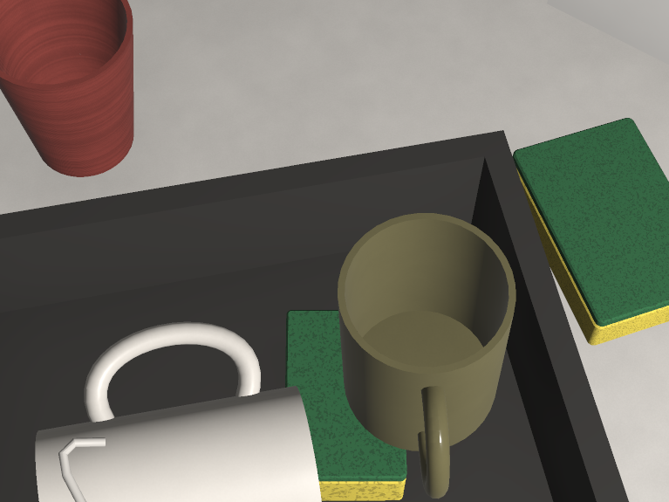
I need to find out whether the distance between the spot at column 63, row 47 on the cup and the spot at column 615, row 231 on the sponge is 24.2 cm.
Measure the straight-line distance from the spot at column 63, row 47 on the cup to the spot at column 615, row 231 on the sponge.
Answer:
About 32.2 cm
